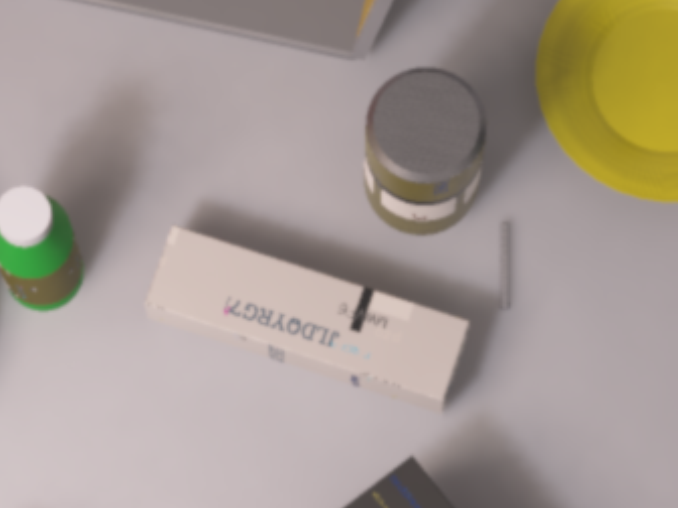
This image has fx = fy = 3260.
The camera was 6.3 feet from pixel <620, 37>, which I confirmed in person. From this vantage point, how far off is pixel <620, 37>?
No need to estimate: it's 6.3 feet.
